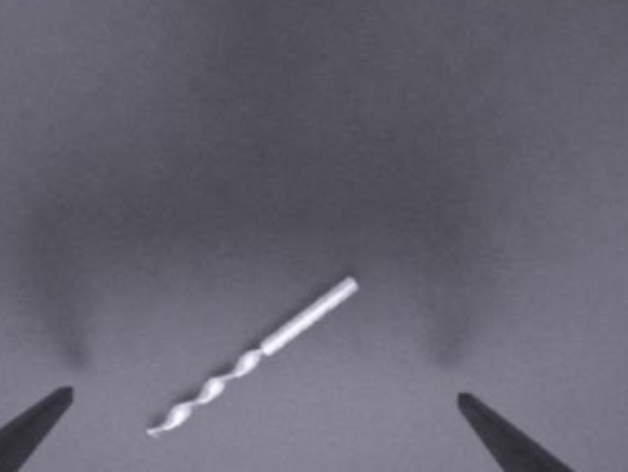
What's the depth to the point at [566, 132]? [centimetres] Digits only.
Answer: 16
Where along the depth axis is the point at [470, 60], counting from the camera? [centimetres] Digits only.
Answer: 16
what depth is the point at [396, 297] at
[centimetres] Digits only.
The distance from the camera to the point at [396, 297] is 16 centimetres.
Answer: 16
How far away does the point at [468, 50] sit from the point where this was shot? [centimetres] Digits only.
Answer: 15
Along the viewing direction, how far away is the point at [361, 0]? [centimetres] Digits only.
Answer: 15
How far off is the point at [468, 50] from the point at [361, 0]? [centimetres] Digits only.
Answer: 3
